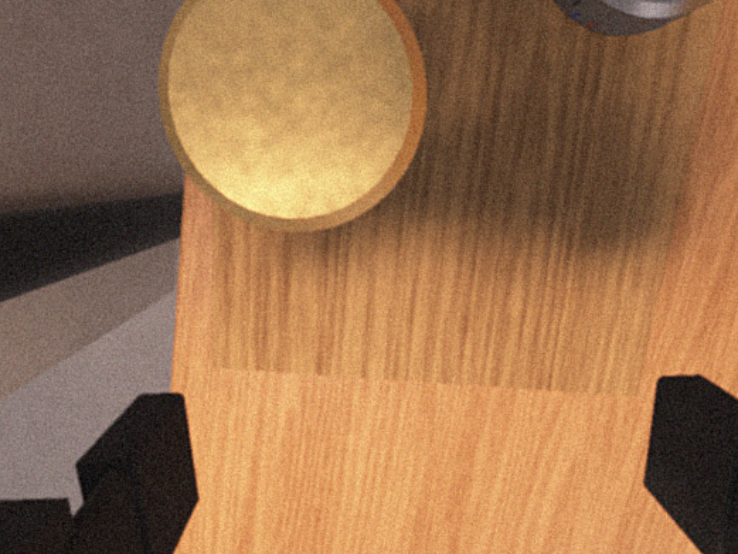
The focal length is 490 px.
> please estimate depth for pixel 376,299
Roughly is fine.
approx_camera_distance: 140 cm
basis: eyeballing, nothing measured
The camera is 25 cm from pixel 376,299.
